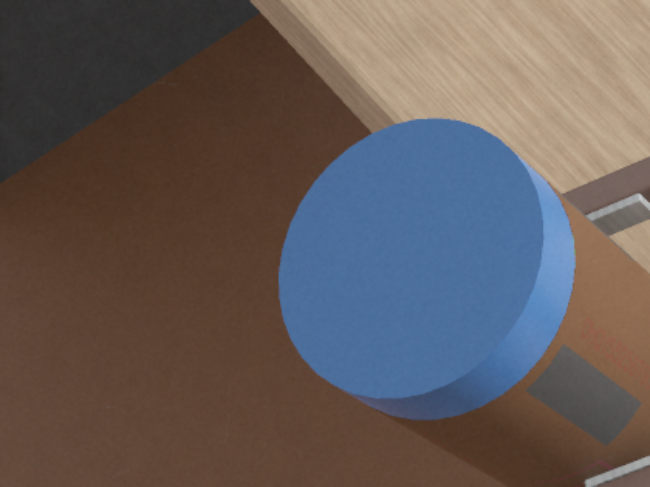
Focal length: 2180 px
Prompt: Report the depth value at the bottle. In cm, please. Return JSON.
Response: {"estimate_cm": 40.8}

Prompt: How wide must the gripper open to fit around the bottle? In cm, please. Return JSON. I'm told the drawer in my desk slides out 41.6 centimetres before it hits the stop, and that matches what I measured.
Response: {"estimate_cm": 5.5}

